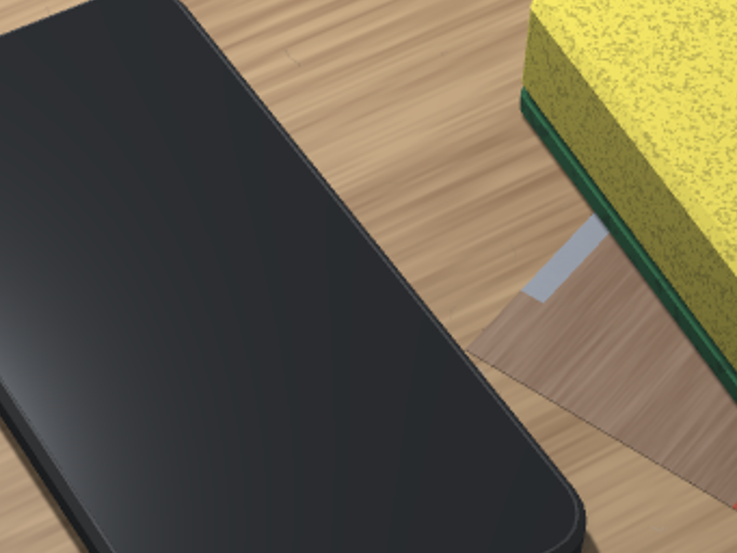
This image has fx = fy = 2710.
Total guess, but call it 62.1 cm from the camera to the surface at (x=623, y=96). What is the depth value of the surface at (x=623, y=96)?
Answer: 48.6 cm
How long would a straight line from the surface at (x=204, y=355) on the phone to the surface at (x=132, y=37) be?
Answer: 8 cm
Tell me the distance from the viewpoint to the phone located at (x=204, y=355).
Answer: 47.2 cm
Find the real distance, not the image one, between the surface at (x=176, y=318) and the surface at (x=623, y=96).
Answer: 8.9 cm
